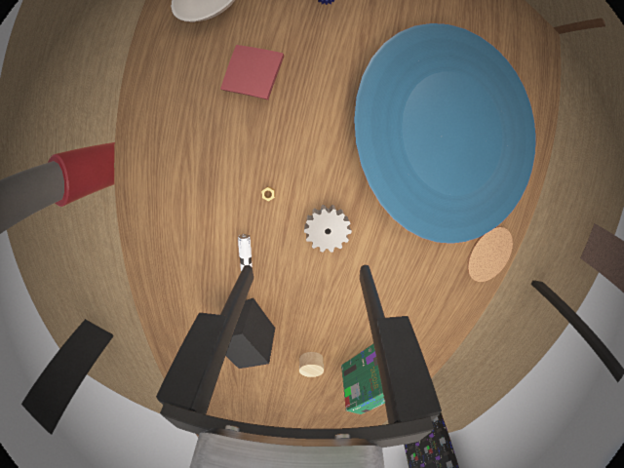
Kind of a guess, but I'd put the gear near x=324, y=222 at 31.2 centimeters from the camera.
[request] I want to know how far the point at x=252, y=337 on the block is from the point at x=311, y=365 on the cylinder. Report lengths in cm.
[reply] Just about 12.7 centimeters.
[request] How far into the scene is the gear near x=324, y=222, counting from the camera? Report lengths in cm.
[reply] Roughly 24.1 centimeters.
